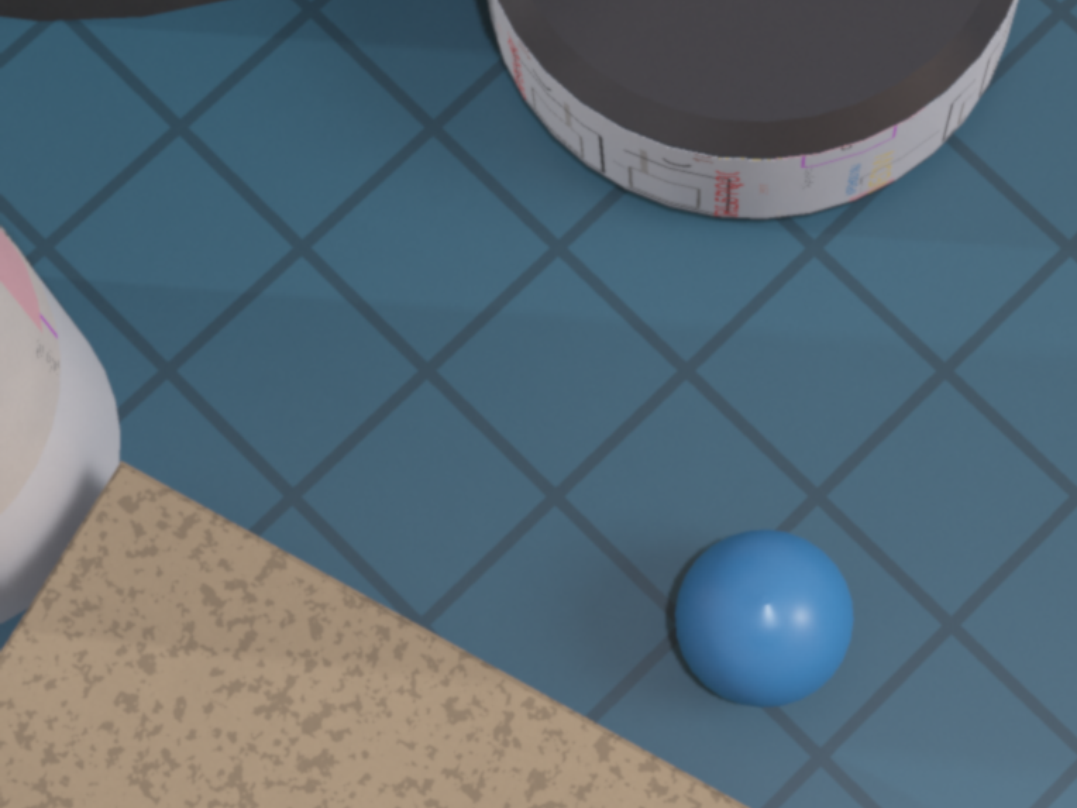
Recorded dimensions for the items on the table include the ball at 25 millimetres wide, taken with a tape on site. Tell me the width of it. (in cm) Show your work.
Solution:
Physical size ≈ 2.5 cm (as stated)
Answer: 2.5 cm
